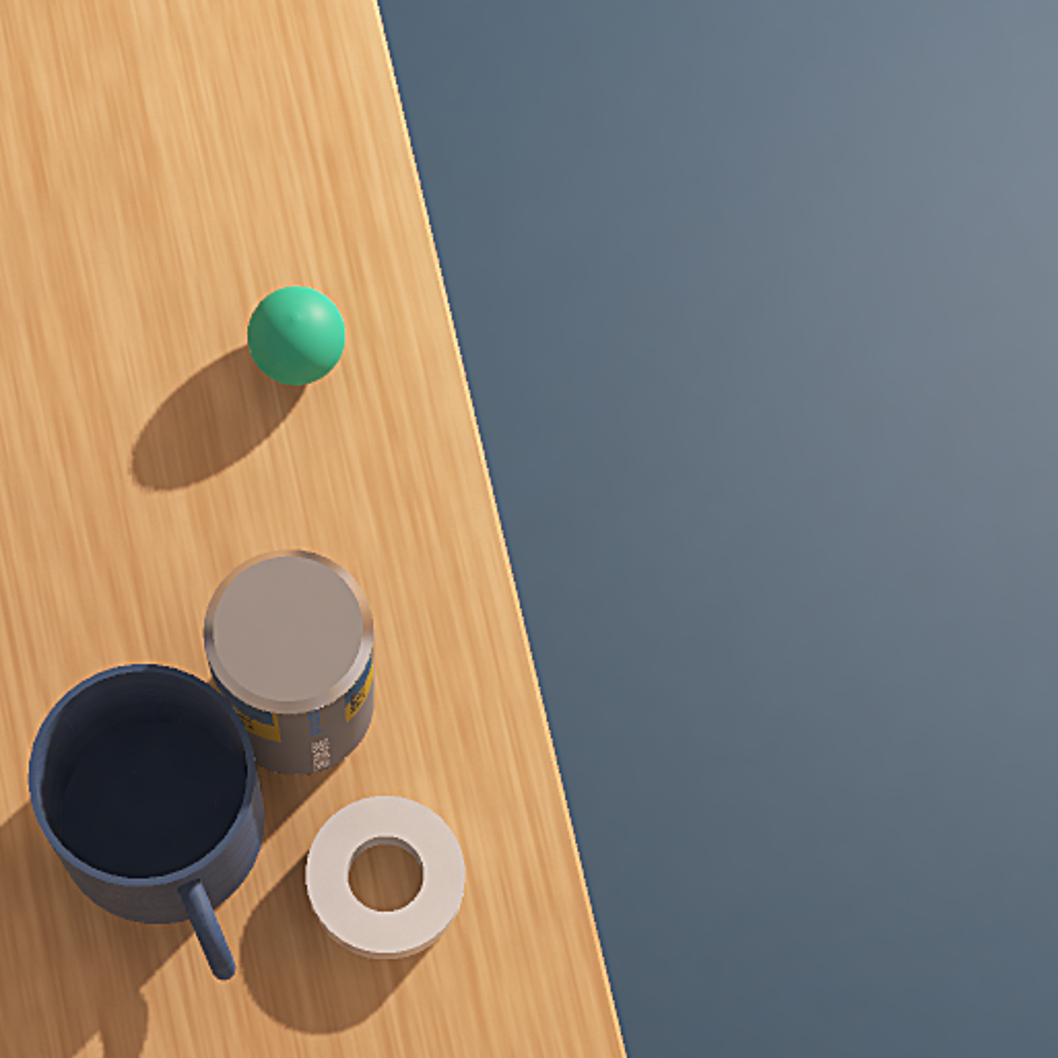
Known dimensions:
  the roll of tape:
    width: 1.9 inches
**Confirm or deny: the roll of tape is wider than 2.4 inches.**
no

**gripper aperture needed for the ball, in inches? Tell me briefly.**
1.2 inches

